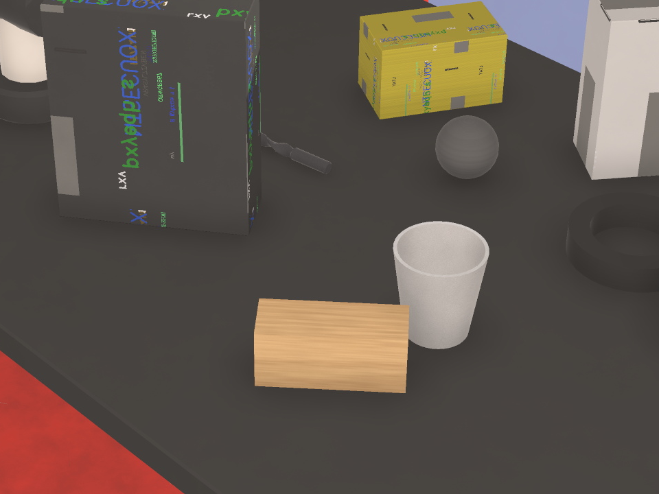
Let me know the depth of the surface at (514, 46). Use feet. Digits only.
5.7
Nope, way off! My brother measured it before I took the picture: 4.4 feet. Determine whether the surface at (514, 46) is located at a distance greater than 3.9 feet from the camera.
Yes
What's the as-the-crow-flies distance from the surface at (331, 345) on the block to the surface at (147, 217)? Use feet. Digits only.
0.7
